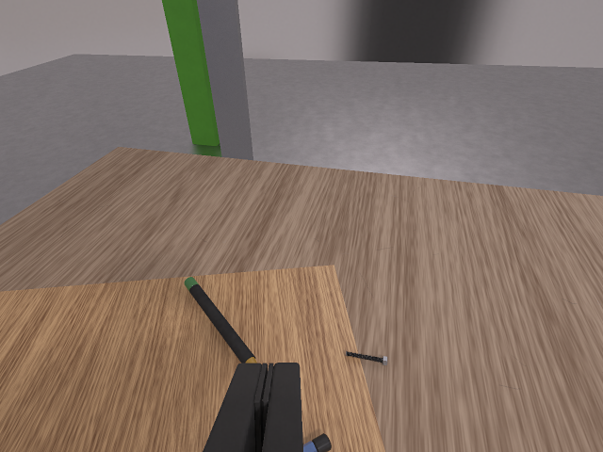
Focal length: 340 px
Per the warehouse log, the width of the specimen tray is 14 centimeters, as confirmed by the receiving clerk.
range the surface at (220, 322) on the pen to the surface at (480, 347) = 21 centimeters
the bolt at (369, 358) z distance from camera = 26 centimeters
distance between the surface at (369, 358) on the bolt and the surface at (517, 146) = 242 centimeters
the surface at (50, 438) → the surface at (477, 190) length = 50 centimeters
